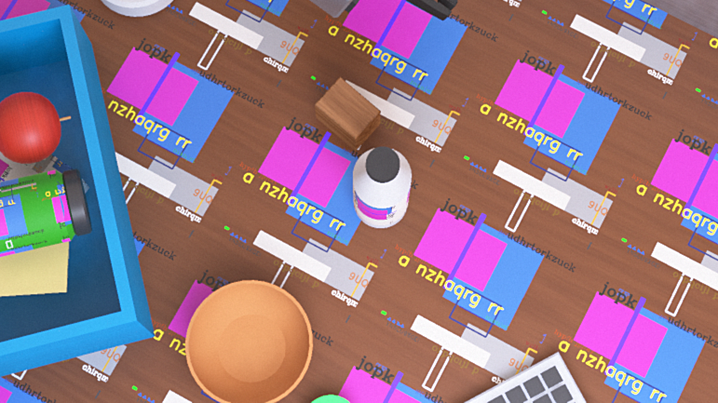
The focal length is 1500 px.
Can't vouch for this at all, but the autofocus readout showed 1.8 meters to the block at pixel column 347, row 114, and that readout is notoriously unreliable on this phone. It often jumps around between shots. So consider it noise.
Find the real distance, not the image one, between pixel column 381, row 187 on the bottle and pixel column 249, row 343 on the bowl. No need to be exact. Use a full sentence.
Between pixel column 381, row 187 on the bottle and pixel column 249, row 343 on the bowl, the distance is 0.2 meters.
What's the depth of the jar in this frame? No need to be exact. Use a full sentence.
Along the camera's viewing axis, the jar is 1.3 meters out.
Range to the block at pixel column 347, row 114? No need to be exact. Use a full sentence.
The range from the camera to the block at pixel column 347, row 114 is 1.4 meters.
